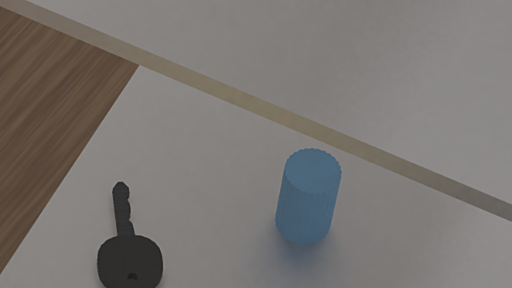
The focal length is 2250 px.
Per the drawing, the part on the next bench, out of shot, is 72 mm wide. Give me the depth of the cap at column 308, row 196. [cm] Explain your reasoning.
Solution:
Physical span ≈ 2.0 cm
Opposite edges: (280, 190), (335, 201)
Span in the image = √((335 − 280)² + (201 − 190)²) = 56 px
Distance from the camera = focal length × physical span / span in the image = 2250 × 2.0 / 56 = 80.4 cm
